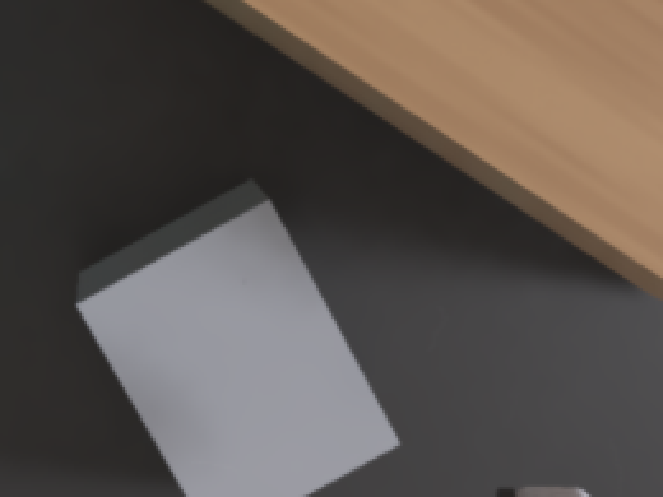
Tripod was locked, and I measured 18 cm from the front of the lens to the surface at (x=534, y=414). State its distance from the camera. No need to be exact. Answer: 18 cm
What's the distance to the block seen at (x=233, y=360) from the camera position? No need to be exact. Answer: approximately 15 cm
